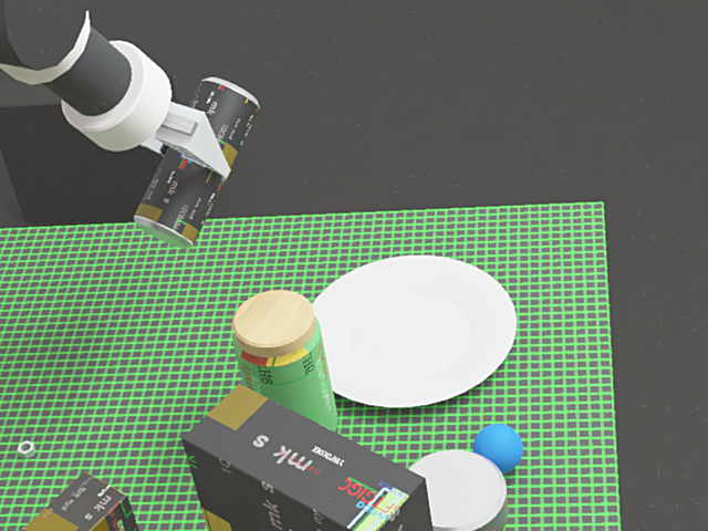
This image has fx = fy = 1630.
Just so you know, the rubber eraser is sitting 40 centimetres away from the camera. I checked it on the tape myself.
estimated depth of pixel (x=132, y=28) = 361.2 centimetres
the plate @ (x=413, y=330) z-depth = 143.6 centimetres
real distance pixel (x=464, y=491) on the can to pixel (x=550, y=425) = 12.3 centimetres
